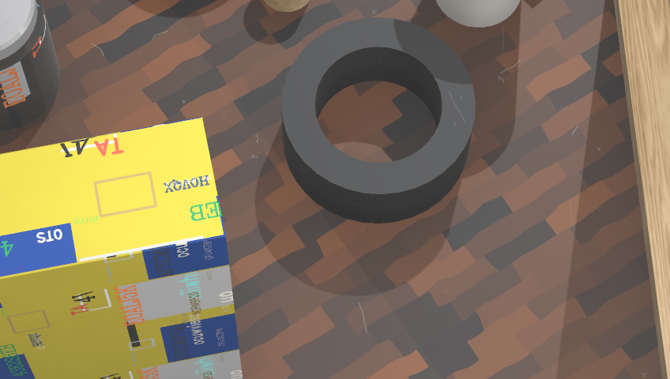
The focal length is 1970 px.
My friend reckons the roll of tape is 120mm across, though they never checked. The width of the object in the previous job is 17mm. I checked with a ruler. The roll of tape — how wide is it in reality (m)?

0.11

